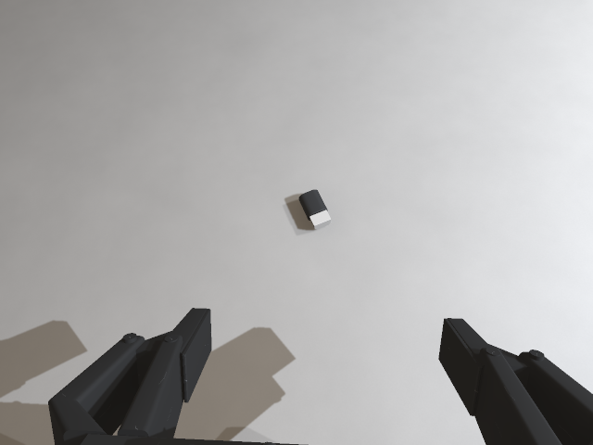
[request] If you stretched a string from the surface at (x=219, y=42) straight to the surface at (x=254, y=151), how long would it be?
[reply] 14.2 cm.
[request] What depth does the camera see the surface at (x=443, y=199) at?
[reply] 26.6 cm.
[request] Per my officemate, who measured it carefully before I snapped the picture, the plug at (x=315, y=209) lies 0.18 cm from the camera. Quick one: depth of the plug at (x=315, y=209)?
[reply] Roughly 26 cm. The 0.18 cm figure must have the wrong number or unit.
